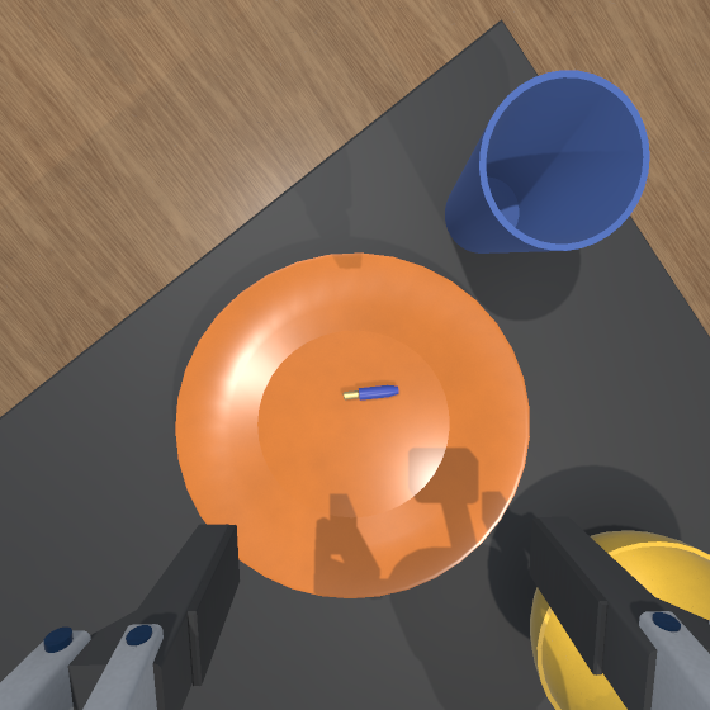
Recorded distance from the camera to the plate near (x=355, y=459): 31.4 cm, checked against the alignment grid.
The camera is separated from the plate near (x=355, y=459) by 31.4 cm.
